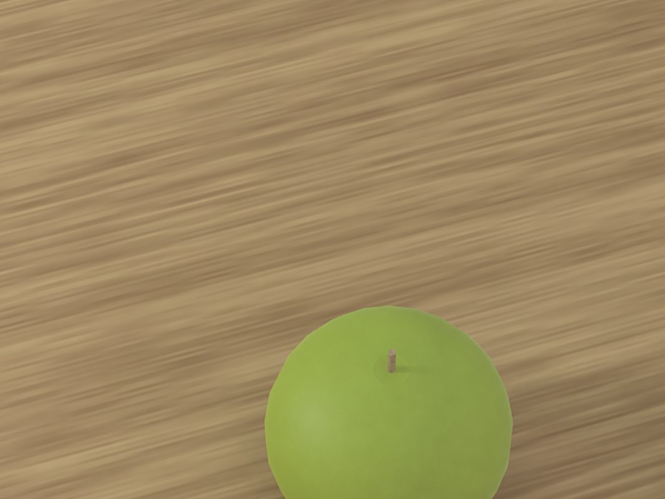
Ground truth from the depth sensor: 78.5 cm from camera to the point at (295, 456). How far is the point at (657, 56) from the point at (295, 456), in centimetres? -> 25.1 cm
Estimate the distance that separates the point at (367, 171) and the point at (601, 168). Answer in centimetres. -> 8.6 cm
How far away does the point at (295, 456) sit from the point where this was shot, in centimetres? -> 78.5 cm
